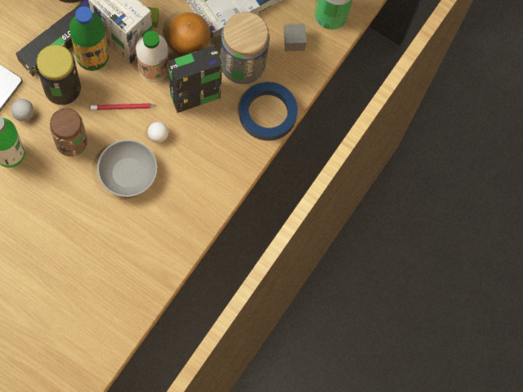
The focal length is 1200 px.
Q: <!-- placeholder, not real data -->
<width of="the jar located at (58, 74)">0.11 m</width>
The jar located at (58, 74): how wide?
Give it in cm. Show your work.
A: Distance from the camera ≈ 220.6 cm
Opposite edges: (41, 80), (76, 69)
Apparent span = √((76 - 41)² + (80 - 69)²) = 37 px
Physical span = distance from the camera × apparent span / focal length = 220.6 × 37 / 1200 = 6.8 cm
